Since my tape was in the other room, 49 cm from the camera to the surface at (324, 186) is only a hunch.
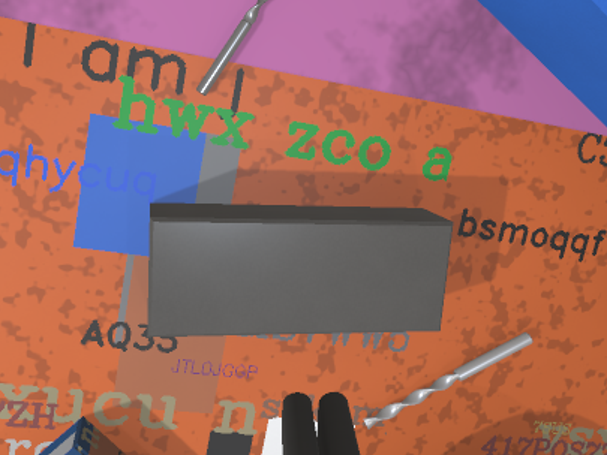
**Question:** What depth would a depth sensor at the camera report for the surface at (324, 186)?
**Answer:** Roughly 18.7 cm.

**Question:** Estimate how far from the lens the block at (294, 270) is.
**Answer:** The depth is 16.7 cm.

